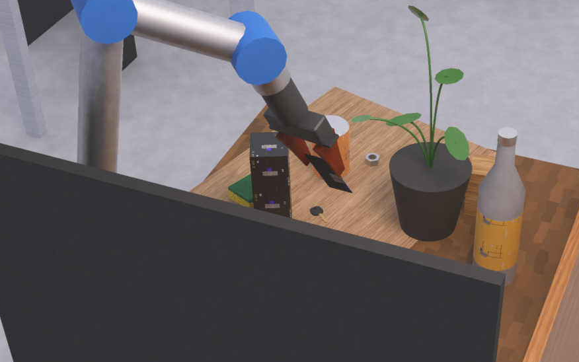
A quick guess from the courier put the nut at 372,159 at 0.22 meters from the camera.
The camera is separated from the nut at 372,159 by 2.12 meters.
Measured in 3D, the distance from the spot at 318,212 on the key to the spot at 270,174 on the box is 0.18 meters.
